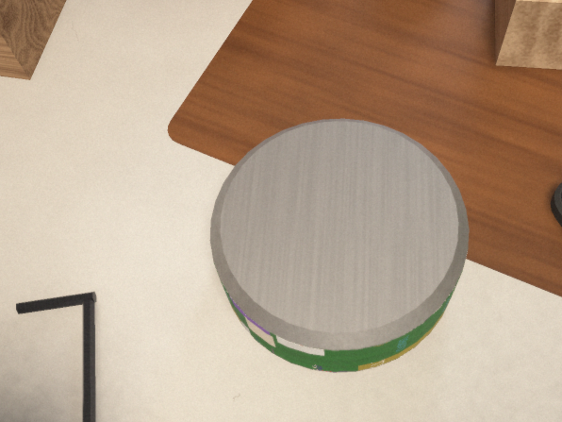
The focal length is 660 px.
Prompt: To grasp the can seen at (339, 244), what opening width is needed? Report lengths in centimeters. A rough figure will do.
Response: 8

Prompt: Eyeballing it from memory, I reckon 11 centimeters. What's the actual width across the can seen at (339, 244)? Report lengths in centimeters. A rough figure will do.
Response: 8

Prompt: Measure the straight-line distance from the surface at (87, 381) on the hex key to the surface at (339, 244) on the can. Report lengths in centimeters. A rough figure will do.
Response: 10

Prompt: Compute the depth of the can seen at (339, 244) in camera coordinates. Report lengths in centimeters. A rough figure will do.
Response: 21

